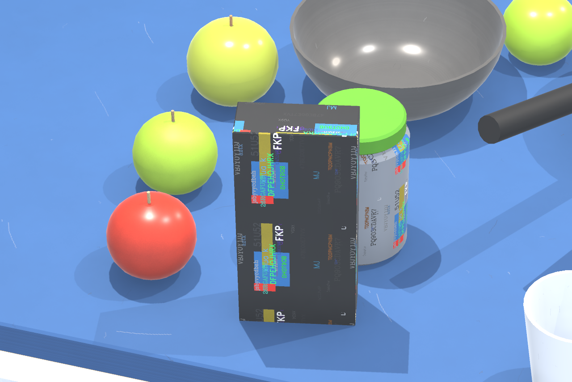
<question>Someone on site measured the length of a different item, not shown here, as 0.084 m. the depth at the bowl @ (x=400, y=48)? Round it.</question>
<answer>Around 1.7 m</answer>
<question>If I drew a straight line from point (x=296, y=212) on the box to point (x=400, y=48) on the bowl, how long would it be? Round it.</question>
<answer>Around 0.4 m</answer>
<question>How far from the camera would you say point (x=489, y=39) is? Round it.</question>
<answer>Around 1.7 m</answer>
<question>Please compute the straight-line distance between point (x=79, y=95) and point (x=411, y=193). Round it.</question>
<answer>Around 0.3 m</answer>
